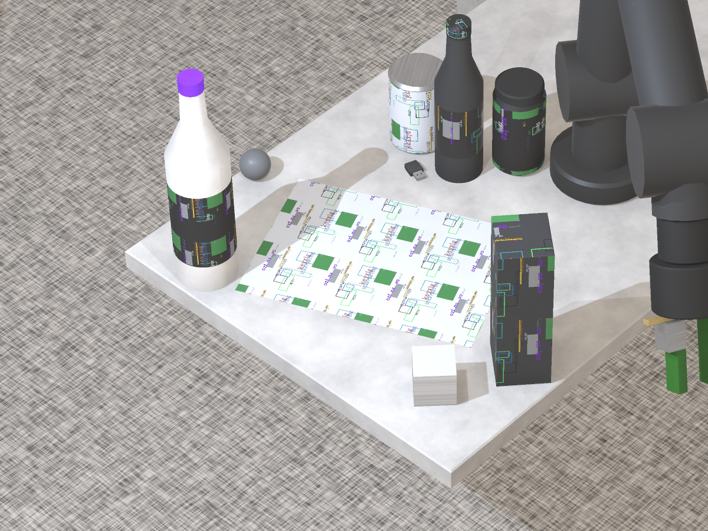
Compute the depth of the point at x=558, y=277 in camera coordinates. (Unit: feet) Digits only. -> 10.9
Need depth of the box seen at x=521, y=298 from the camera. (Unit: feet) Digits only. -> 10.2
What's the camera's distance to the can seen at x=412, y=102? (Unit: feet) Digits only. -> 11.2
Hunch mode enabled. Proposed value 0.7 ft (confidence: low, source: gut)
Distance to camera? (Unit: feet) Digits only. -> 11.2
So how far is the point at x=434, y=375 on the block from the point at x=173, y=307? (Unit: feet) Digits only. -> 4.5
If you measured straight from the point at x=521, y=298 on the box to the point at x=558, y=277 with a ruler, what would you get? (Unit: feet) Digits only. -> 0.8
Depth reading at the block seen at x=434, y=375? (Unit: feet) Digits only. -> 10.3
